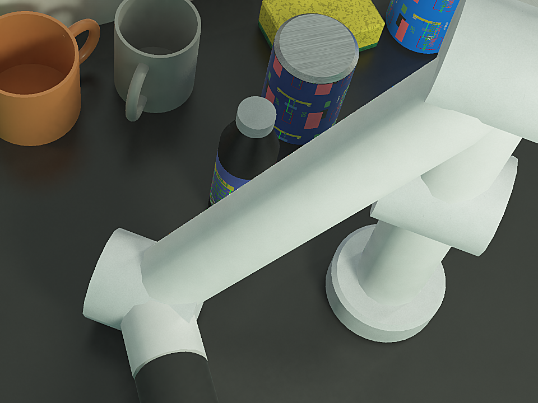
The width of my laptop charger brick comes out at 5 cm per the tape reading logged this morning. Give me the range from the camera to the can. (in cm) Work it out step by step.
Real size ≈ 7.2 cm
Opposite edges: (268, 66), (346, 92)
Size in pixels = √((346 - 268)² + (92 - 66)²) = 82 px
Focal length ≈ 1040 px
Distance = focal length × real size / size in pixels = 1040 × 7.2 / 82 = 91.3 cm
